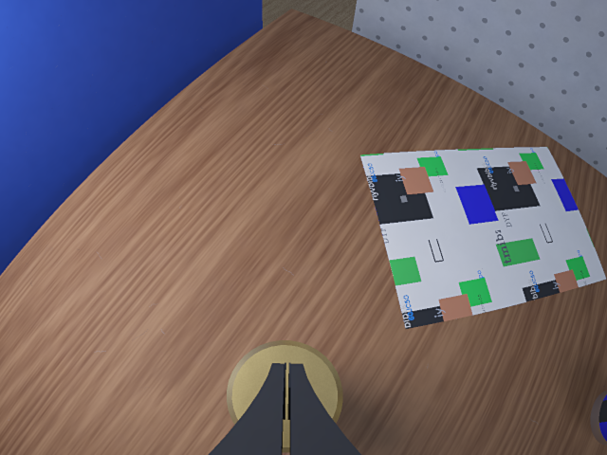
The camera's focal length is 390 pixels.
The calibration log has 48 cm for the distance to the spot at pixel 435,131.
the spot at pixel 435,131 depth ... 48 cm
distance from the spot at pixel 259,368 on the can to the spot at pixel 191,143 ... 30.7 cm
